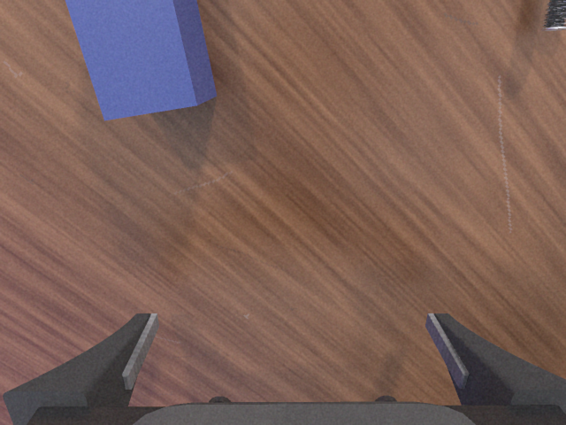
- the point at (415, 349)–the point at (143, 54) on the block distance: 14.1 cm
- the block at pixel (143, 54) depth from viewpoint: 8.2 cm
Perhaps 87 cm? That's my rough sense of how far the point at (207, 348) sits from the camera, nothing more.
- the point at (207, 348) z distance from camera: 14.9 cm
